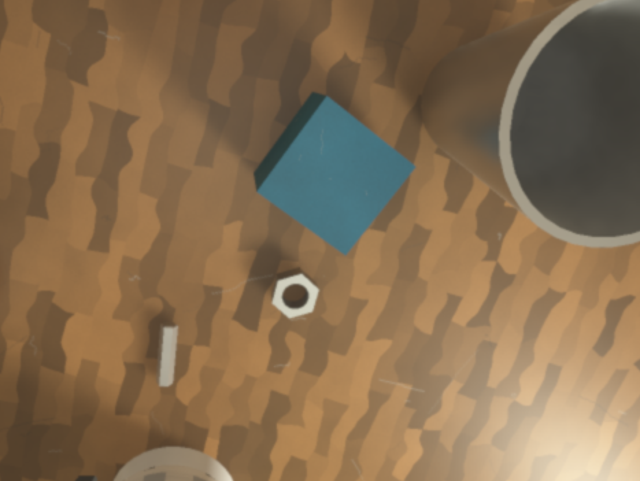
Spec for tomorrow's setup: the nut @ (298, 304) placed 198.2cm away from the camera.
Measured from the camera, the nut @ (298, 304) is 27.9cm away.
